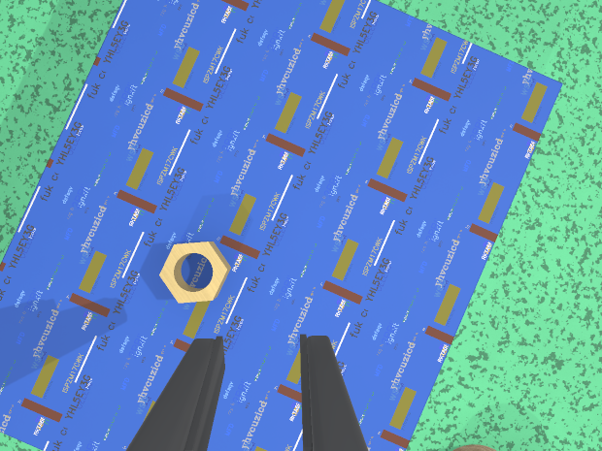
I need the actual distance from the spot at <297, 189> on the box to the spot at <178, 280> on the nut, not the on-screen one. 6.8 cm
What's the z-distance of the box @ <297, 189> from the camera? 22.1 cm
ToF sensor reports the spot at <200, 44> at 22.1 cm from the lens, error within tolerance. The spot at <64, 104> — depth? 31.4 cm
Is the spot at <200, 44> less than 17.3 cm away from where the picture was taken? nope
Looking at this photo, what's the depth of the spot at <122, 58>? 22 cm
